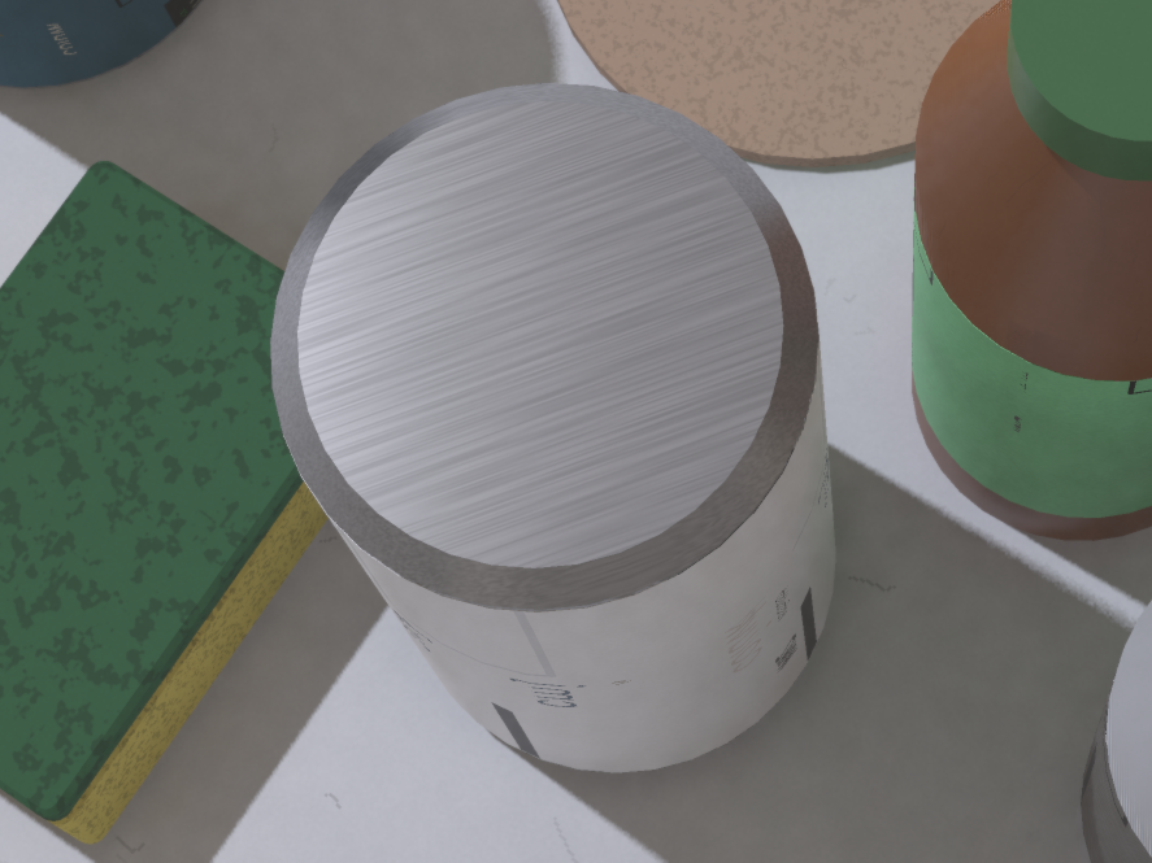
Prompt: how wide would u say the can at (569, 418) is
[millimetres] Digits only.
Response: 64

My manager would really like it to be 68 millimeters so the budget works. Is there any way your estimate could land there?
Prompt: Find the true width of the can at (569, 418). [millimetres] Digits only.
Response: 64

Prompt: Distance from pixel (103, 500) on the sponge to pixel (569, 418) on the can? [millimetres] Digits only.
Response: 122

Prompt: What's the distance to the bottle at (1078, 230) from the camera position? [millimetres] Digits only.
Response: 382

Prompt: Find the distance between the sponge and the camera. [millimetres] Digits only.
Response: 477

